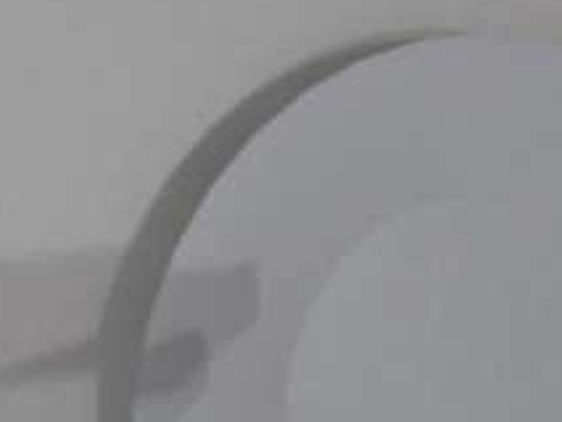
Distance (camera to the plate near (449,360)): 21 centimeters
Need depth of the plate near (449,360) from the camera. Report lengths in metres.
0.21 meters.

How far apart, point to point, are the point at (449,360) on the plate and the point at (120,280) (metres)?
0.083 meters.

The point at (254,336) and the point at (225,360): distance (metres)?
0.009 meters.

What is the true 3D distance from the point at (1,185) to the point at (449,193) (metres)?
0.106 meters.

